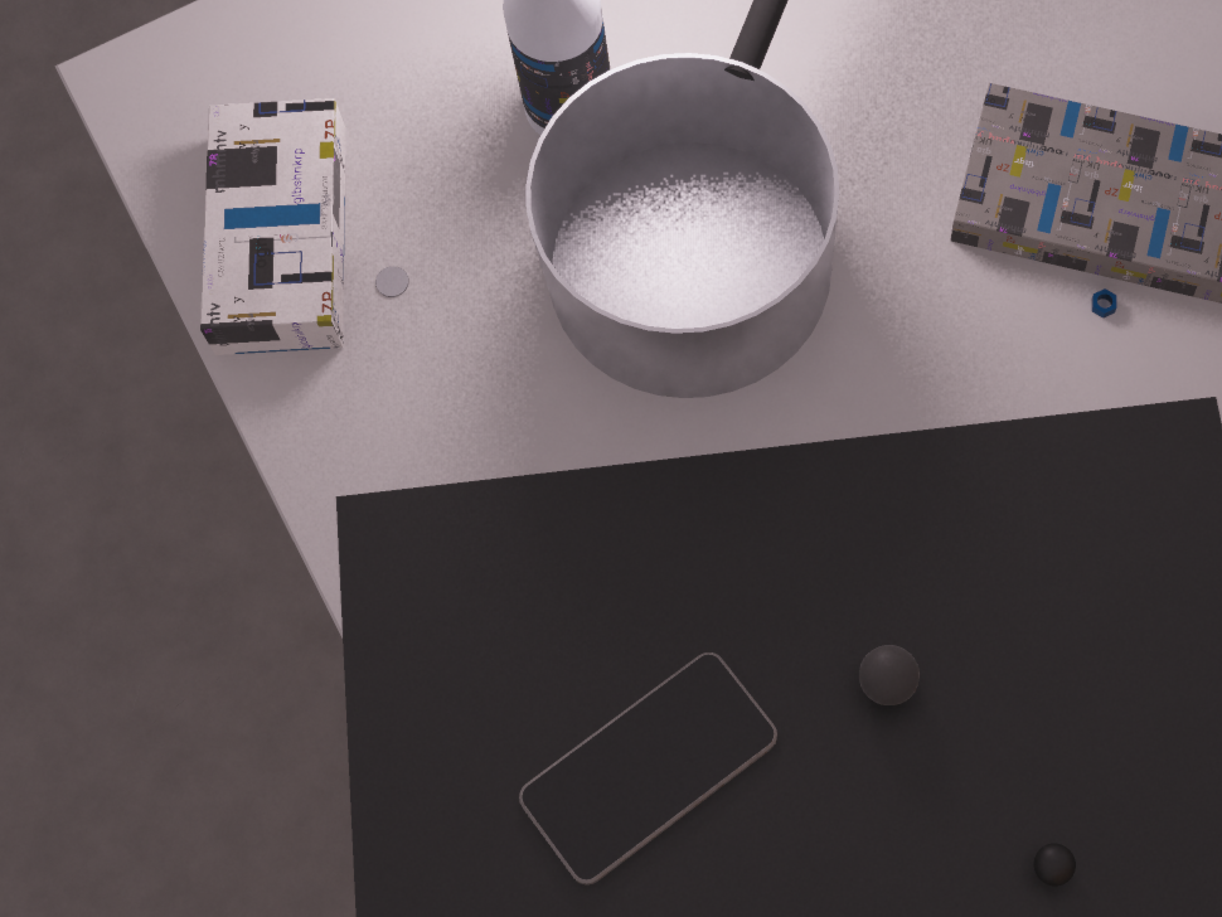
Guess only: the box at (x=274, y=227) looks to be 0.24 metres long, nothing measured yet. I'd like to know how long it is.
0.17 metres

